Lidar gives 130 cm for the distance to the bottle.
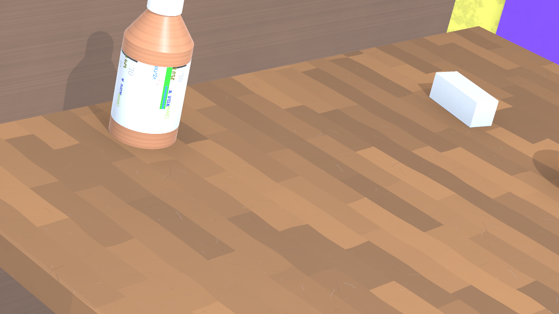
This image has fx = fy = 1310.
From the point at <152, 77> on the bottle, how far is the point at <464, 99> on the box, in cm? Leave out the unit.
43.5
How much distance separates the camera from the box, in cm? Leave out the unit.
156.2
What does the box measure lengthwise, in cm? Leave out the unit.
9.1
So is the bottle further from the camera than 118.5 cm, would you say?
Yes.
